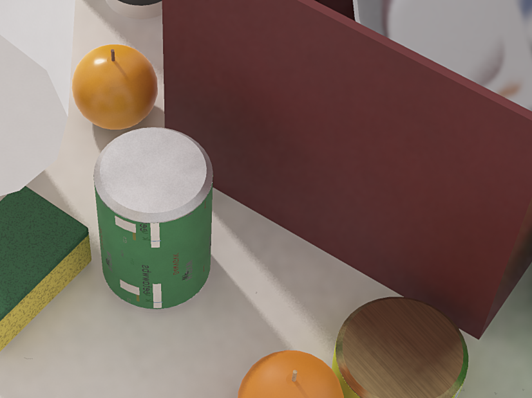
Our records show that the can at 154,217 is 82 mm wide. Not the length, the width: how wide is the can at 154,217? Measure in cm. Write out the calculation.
Physical size = 8.2 cm (from the question)
There's nothing to calculate: the width is 8.2 cm.
